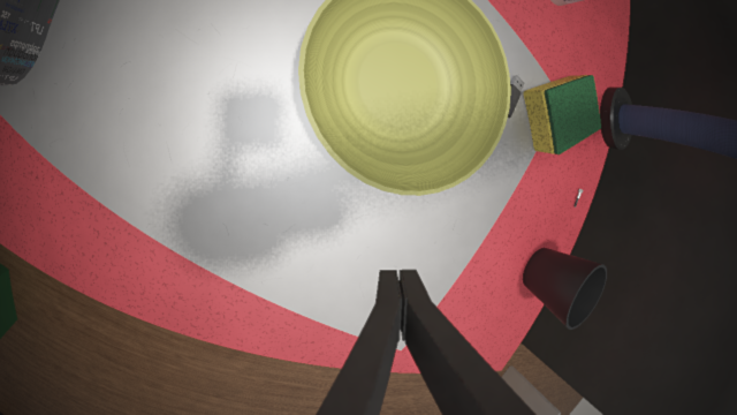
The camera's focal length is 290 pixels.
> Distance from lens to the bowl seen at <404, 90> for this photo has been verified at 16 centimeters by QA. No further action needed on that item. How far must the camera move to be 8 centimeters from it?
8 centimeters
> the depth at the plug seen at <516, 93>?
18.2 centimeters
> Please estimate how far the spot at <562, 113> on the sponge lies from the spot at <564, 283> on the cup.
13.3 centimeters
